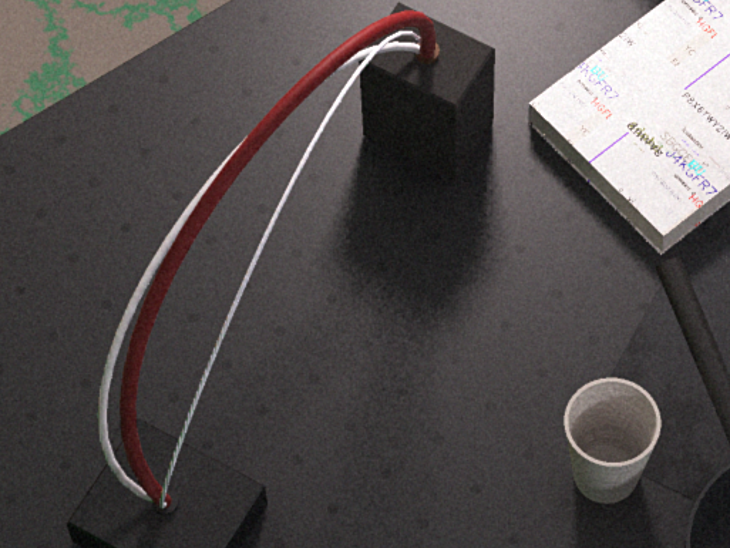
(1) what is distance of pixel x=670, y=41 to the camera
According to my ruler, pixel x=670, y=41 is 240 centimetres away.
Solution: 240 centimetres
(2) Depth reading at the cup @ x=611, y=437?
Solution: approximately 226 centimetres
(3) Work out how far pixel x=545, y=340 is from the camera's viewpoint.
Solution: approximately 232 centimetres
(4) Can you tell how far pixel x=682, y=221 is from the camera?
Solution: approximately 232 centimetres
